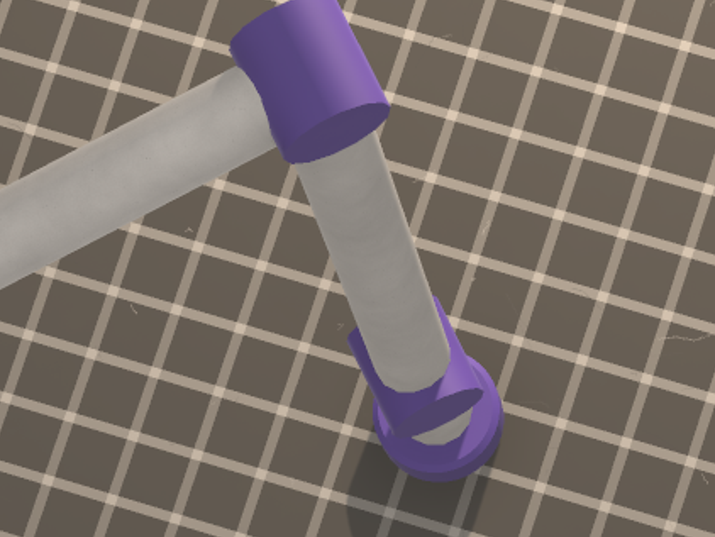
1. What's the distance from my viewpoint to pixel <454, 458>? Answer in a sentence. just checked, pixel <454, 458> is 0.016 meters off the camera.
It looks closer to 3.91 meters, so I'd double-check that 0.016 meters.
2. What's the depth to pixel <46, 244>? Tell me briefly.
About 3.28 meters.
